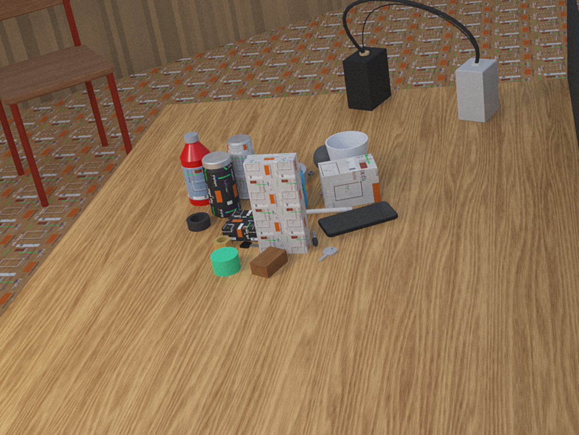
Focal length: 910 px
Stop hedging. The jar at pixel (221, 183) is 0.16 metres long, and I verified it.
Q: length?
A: 0.16 metres
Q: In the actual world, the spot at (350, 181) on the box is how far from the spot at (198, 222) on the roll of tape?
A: 0.37 metres
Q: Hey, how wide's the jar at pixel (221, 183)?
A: 0.07 metres
